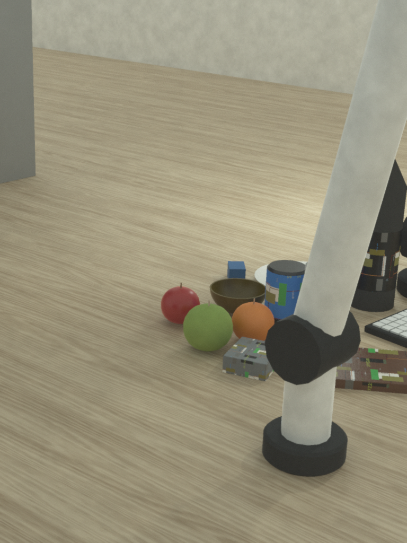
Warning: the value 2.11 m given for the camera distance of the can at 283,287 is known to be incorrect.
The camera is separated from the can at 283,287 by 1.62 m.
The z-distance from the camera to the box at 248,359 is 1.47 m.
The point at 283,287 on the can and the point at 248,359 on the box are 0.2 m apart.
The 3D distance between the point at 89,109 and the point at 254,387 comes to 2.37 m.
